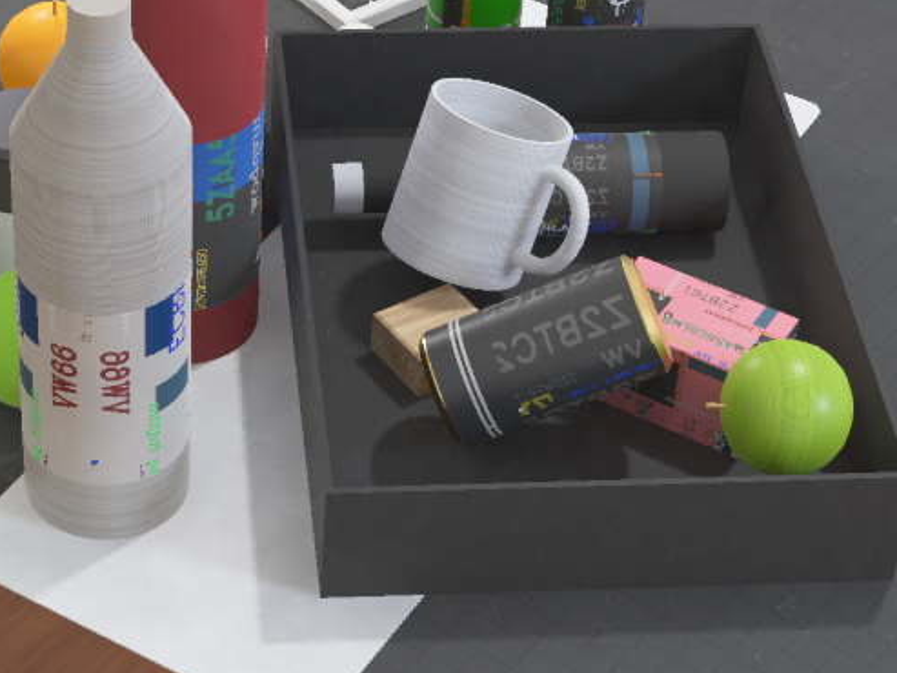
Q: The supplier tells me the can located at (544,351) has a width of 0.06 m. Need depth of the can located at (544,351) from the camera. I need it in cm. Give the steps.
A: Actual span ≈ 6.0 cm, as given
Opposite edges: (522, 295), (565, 409)
Apparent span = sqrt((565 - 522)^2 + (409 - 295)^2) = 122 px
Focal length ≈ 2740 px
Distance = focal length * actual span / apparent span = 2740 * 6.0 / 122 = 134.8 cm
